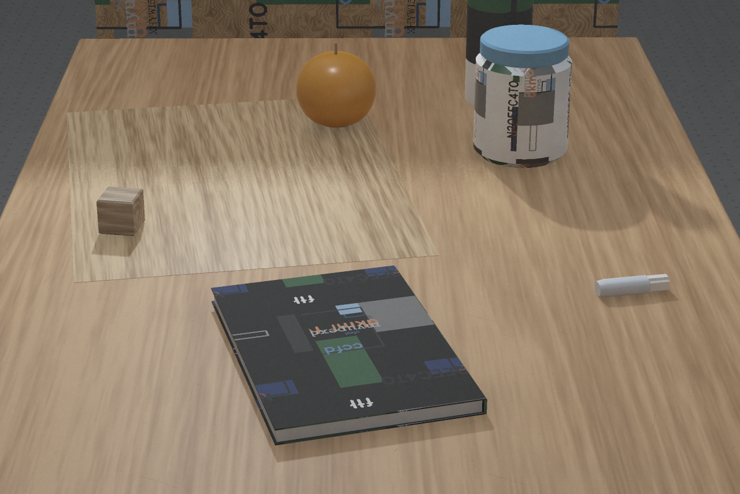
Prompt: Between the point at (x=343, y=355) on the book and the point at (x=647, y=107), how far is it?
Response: 22.4 inches

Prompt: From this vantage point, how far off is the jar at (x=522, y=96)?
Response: 54.7 inches

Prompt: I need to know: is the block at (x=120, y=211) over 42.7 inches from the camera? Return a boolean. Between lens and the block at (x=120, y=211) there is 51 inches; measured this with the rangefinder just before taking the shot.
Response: true

